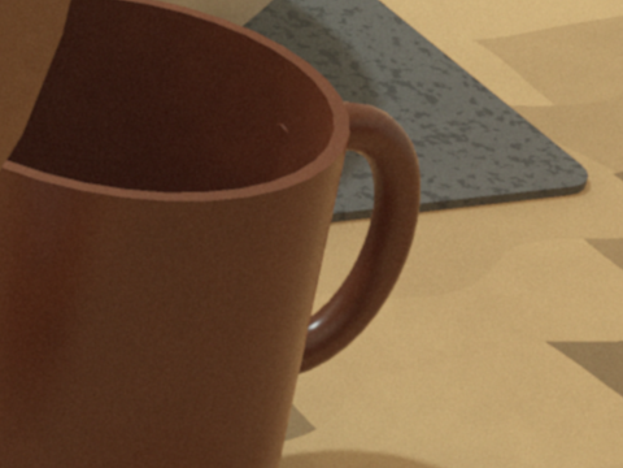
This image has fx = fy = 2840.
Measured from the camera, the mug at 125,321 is 51.1 cm away.
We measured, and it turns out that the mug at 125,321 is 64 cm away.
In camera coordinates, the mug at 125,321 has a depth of 64 cm.
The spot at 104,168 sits 74.2 cm from the camera.
